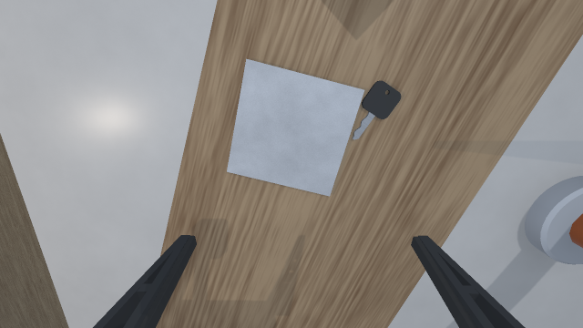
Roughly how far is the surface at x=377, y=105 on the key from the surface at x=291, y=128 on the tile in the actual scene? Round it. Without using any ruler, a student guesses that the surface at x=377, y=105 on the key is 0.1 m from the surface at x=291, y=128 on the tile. 0.08 m
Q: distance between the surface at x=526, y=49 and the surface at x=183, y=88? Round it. 0.29 m
